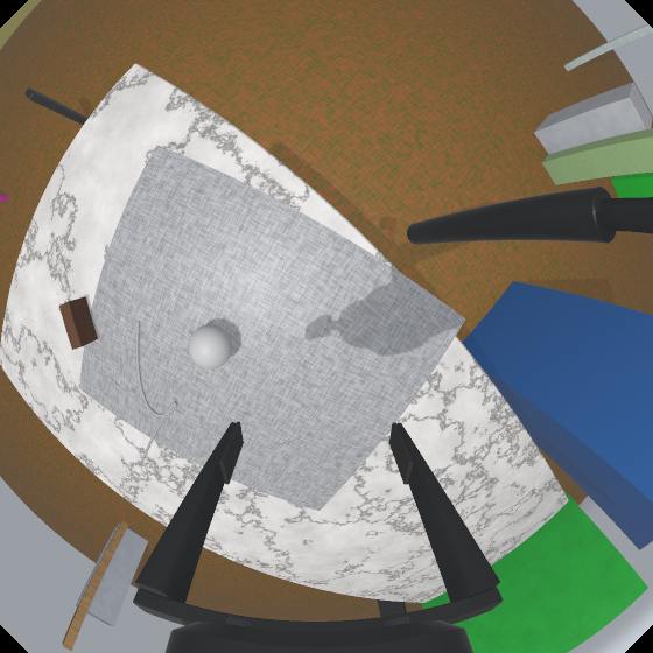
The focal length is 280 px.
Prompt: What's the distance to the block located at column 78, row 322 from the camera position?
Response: around 224 mm

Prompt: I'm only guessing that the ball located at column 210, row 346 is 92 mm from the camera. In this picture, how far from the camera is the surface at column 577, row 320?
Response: around 675 mm

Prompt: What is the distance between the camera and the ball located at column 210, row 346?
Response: around 227 mm

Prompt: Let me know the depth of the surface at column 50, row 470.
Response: around 1265 mm

